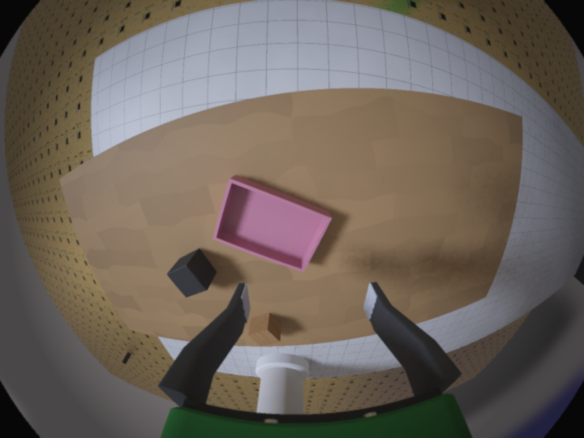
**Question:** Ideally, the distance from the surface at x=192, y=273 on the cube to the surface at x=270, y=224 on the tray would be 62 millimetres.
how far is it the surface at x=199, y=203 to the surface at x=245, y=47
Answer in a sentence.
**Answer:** Measured point to point, the surface at x=199, y=203 and the surface at x=245, y=47 are 153 millimetres apart.

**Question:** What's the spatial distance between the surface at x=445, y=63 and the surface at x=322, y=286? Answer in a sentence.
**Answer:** As the crow flies, the surface at x=445, y=63 to the surface at x=322, y=286 is 283 millimetres.

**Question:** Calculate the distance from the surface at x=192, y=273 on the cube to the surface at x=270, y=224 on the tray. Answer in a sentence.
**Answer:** The 3D distance between the surface at x=192, y=273 on the cube and the surface at x=270, y=224 on the tray comes to 90 millimetres.

